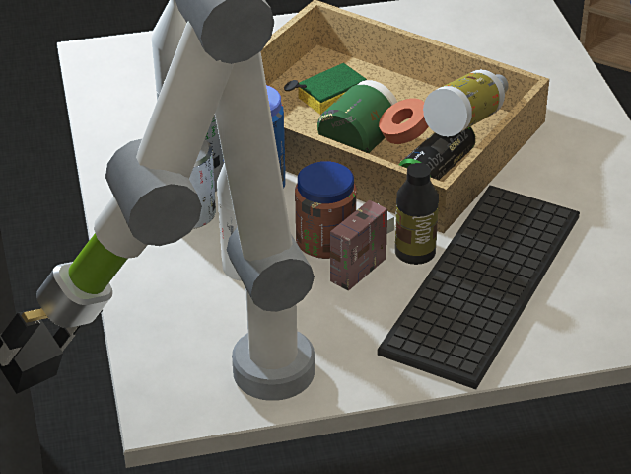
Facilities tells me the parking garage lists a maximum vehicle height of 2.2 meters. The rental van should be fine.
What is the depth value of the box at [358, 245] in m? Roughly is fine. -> ~1.9 meters
